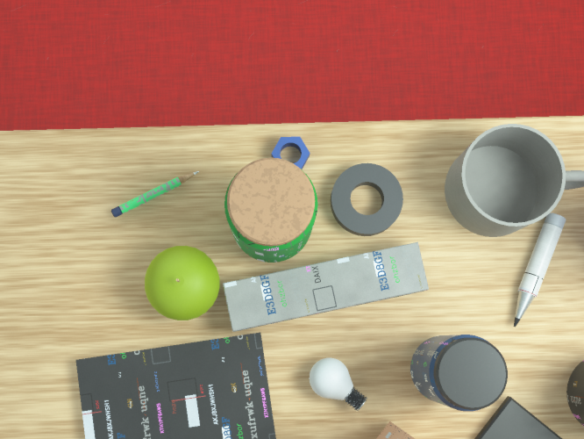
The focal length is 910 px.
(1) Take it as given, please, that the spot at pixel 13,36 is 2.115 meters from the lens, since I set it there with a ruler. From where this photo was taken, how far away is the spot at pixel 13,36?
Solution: It's 2.115 meters away.
